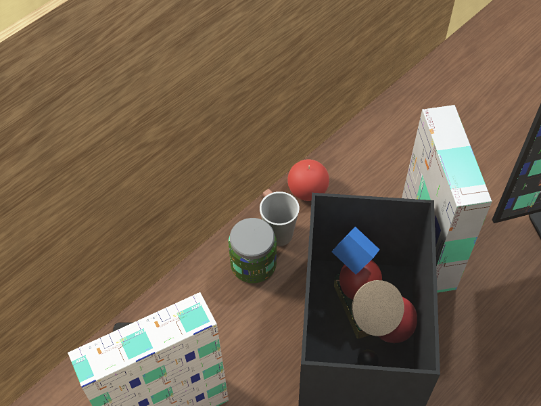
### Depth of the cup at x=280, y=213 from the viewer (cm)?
151.8

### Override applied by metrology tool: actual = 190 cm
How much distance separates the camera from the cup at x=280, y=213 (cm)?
190

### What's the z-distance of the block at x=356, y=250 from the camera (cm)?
164.5

